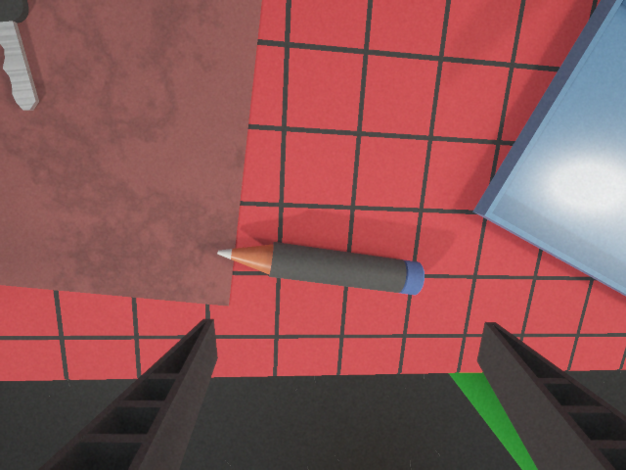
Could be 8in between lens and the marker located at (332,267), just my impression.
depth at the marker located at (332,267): 7in
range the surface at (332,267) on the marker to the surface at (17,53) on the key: 6in
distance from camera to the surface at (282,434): 44in
